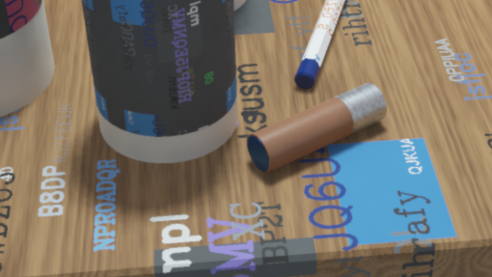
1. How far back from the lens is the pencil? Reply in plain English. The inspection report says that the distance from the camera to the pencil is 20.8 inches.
I'll go with the given 20.8 inches.
